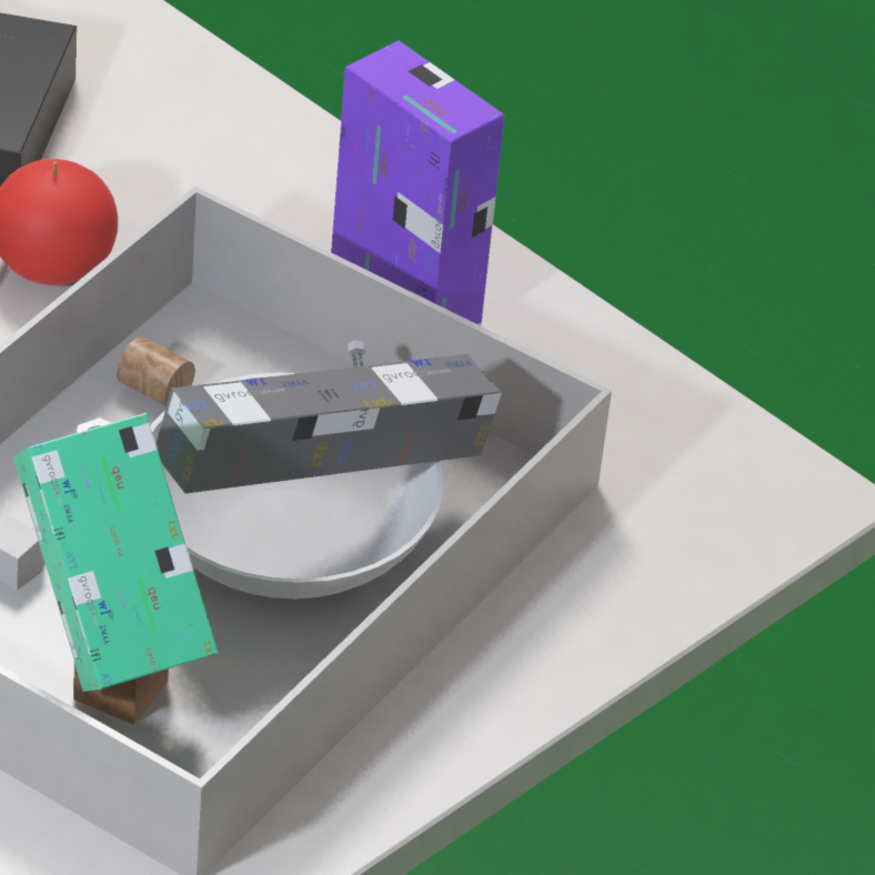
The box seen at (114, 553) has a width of 0.08 m.
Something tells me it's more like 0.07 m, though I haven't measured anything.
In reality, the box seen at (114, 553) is 0.08 m wide.
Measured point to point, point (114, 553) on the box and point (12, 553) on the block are 0.16 m apart.
